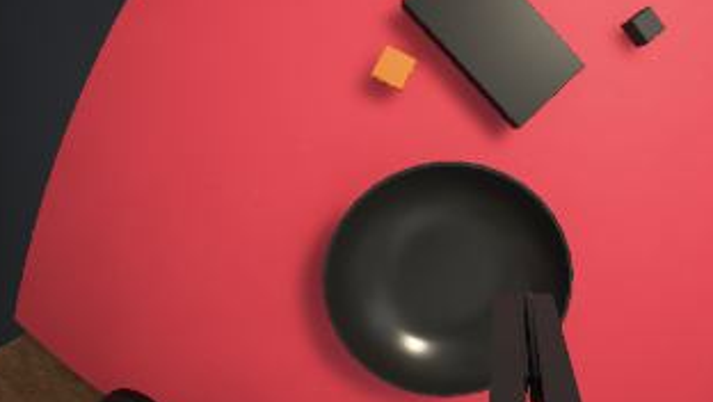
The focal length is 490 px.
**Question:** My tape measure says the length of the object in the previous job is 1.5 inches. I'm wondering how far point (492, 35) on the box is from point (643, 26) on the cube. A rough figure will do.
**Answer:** 5 inches

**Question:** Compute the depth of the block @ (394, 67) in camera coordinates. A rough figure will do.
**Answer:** 13 inches

